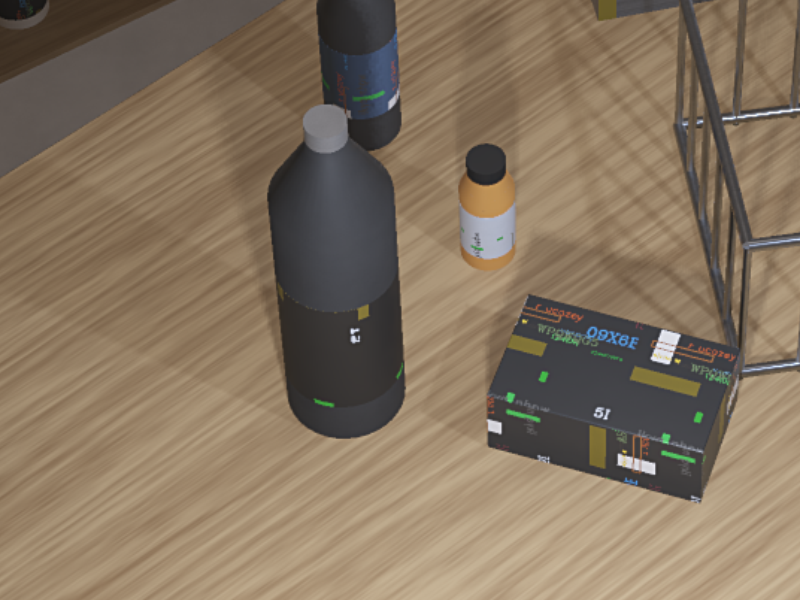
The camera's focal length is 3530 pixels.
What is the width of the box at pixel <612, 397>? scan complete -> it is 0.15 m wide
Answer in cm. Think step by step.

Physical size = 15.0 cm (given)
So the width is 15.0 cm.
